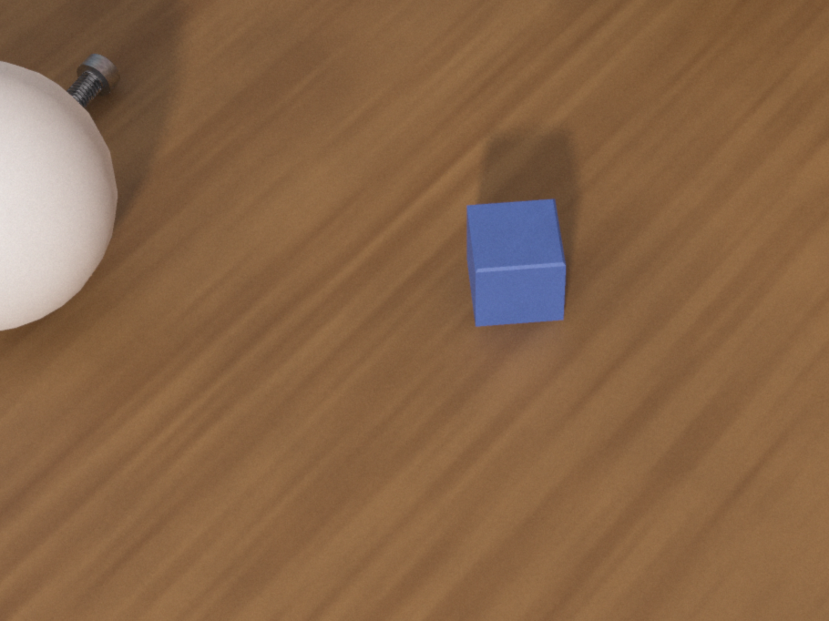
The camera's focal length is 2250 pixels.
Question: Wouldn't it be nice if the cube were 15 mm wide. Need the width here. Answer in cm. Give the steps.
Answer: Depth ≈ 46.6 cm
Endpoints: (468, 266), (564, 258)
Apparent size = √((564 - 468)² + (266 - 258)²) = 96 px
Real size = depth × apparent size / focal length = 46.6 × 96 / 2250 = 2.0 cm
